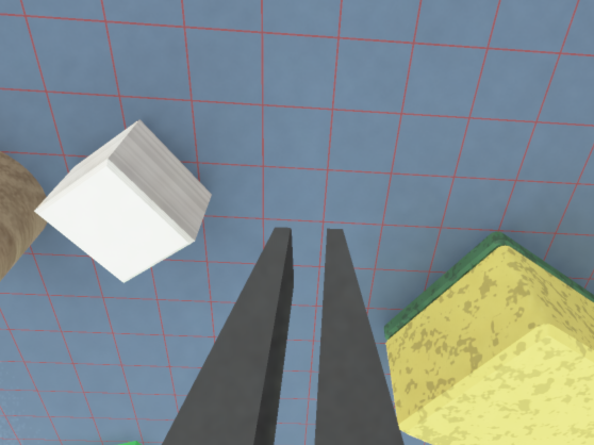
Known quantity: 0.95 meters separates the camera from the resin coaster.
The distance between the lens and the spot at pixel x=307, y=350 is 0.178 meters.
